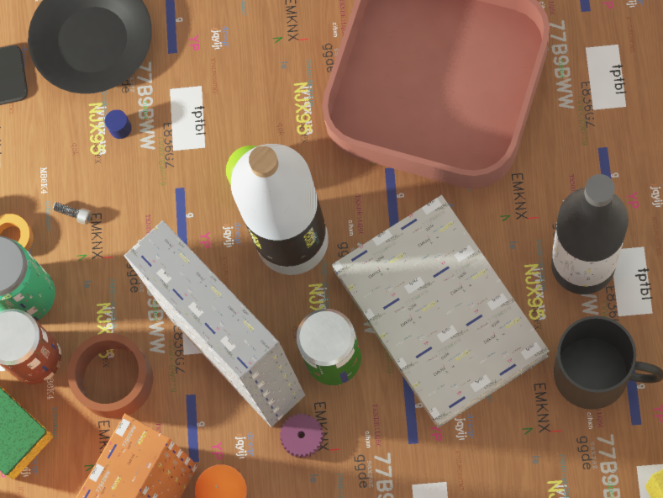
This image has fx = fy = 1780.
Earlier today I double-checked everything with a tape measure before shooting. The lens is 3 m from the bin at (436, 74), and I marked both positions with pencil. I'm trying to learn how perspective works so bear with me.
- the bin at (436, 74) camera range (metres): 3
